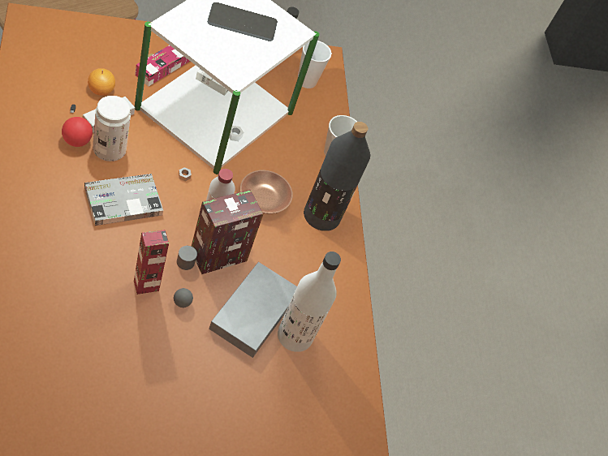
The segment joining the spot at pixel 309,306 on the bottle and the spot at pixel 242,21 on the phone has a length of 0.67 m.
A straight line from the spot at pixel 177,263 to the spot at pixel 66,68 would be 0.59 m long.
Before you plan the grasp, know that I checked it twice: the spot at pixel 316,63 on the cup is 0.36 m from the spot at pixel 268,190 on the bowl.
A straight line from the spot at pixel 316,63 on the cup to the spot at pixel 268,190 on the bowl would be 0.36 m long.
